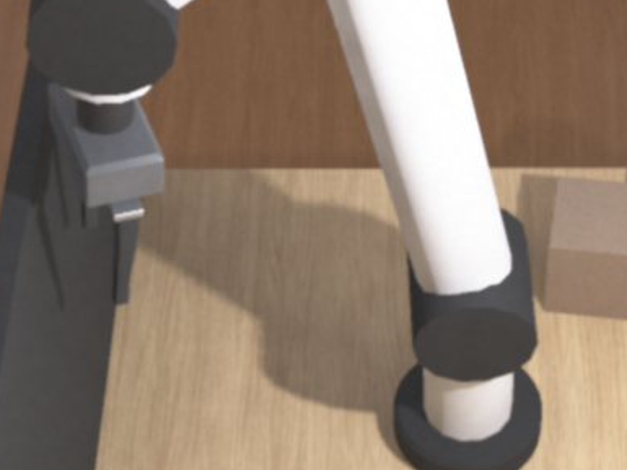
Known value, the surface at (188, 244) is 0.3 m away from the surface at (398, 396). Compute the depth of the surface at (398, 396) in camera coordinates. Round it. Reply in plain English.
It's 1.7 m away.
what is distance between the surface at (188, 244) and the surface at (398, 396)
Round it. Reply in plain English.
It comes to 0.3 m.
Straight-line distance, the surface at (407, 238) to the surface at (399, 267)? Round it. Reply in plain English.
I get 0.4 m.
